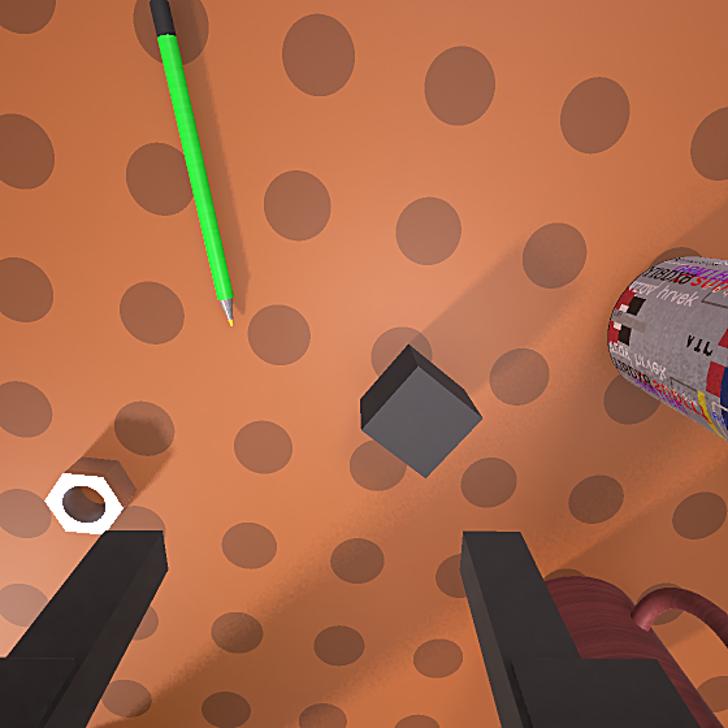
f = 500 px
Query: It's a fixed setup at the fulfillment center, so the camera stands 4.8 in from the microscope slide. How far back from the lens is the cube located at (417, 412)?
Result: Roughly 8.2 in
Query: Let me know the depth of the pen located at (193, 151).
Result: Roughly 8.1 in
